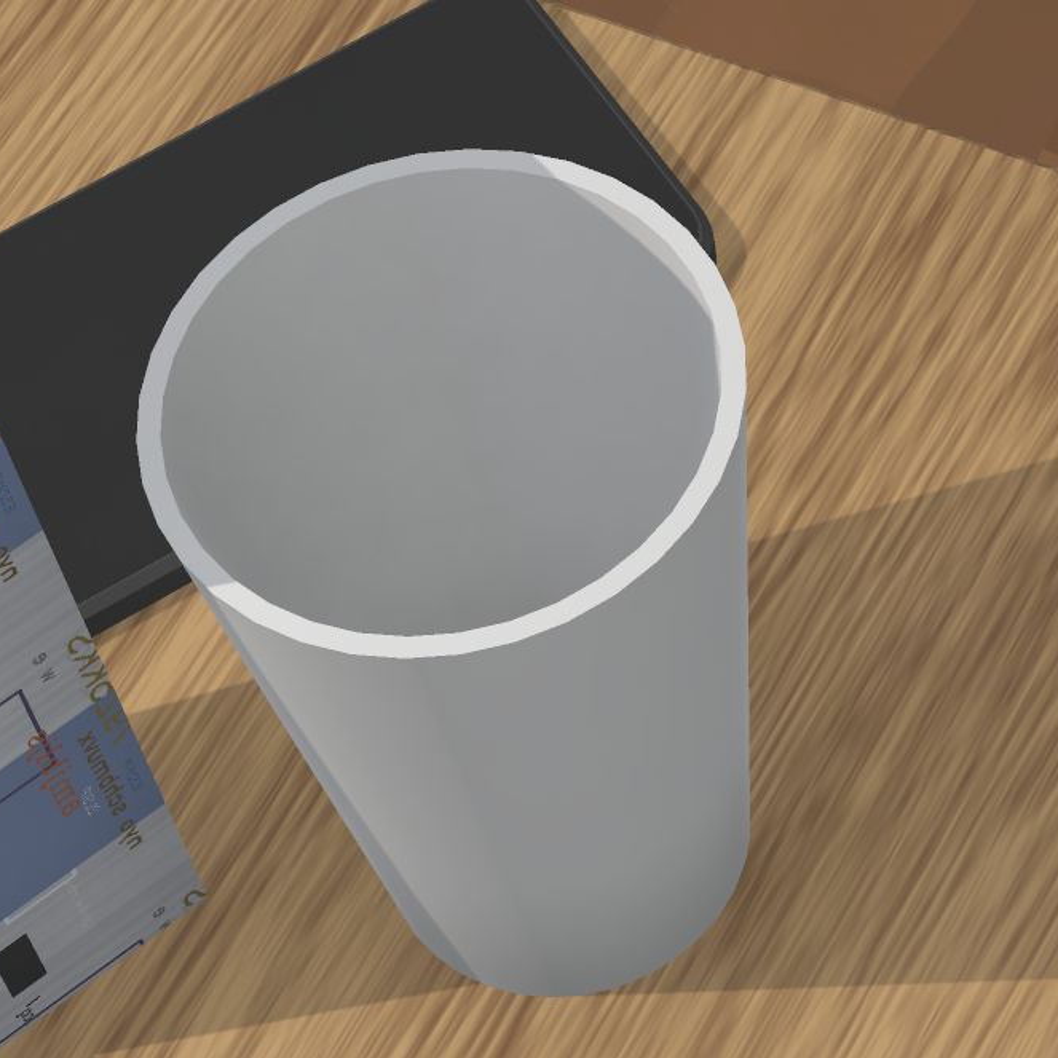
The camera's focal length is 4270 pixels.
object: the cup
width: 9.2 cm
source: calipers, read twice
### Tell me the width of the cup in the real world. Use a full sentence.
The span of the cup from edge to edge is 9.2 cm.

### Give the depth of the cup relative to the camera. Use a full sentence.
The distance between the lens and the cup is 75.2 cm.

